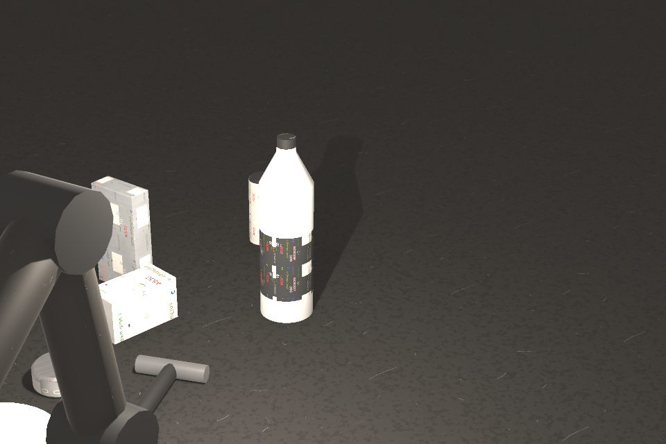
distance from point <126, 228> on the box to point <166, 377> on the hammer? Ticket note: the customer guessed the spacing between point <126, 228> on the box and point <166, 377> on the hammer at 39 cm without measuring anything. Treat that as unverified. Approximately 33 cm.
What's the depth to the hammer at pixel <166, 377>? Approximately 167 cm.
